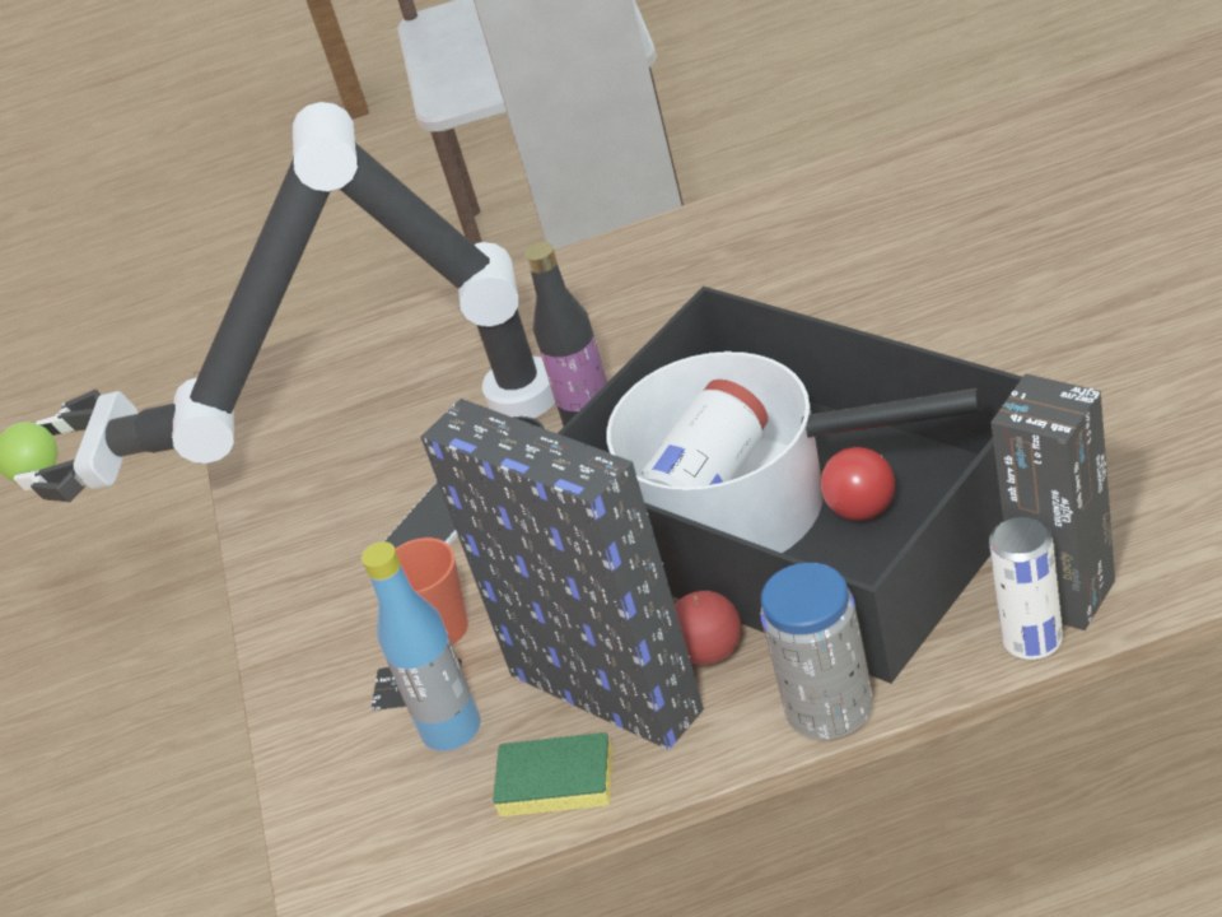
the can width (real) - 0.05 m
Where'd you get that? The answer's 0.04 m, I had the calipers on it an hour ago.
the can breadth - 0.04 m
